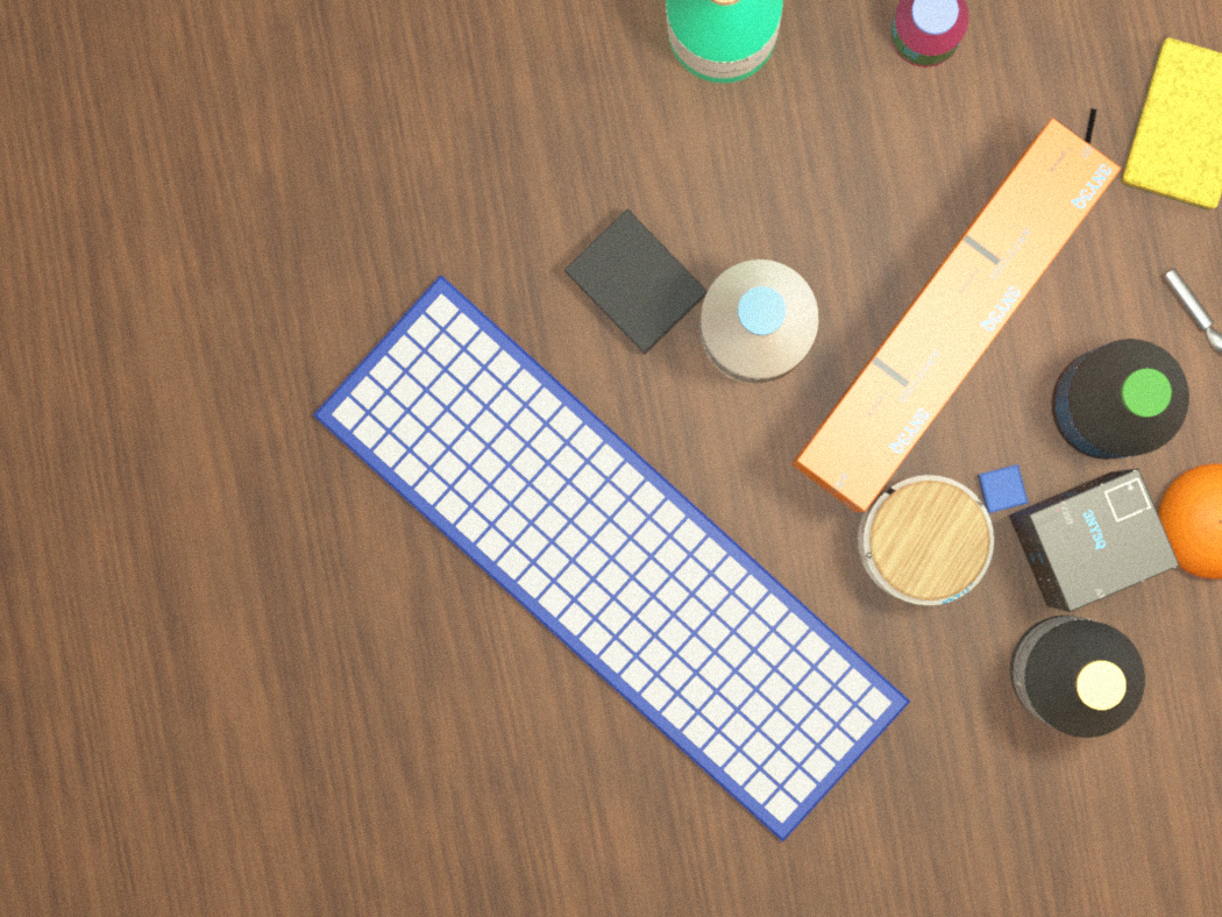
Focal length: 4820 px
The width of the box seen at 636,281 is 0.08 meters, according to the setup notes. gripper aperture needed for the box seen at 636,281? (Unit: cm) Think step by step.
Actual size = 8.0 cm (your figure)
So the width is 8.0 cm.
